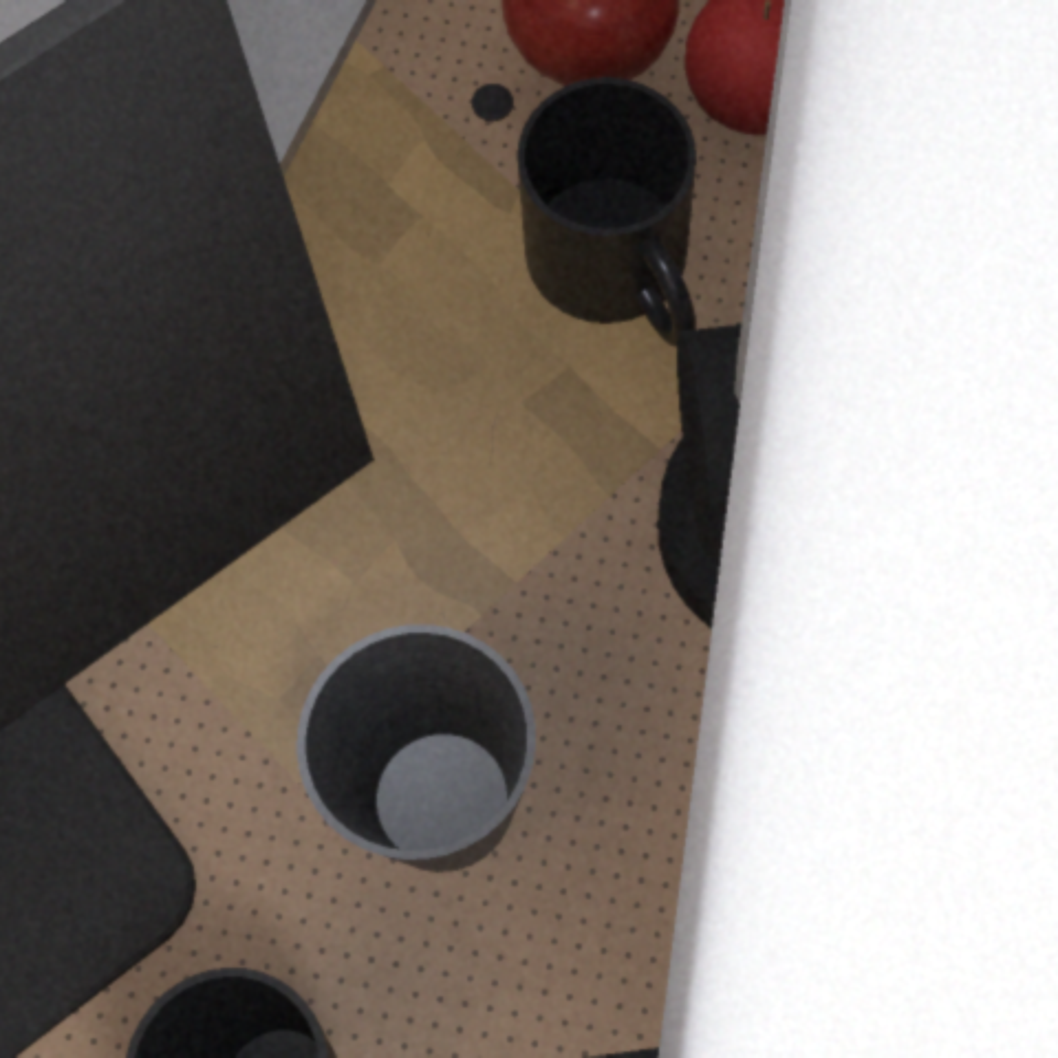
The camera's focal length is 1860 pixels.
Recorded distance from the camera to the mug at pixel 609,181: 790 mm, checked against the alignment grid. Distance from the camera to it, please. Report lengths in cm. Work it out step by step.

Depth ≈ 79.0 cm (from the question)
Answer: 79.0 cm
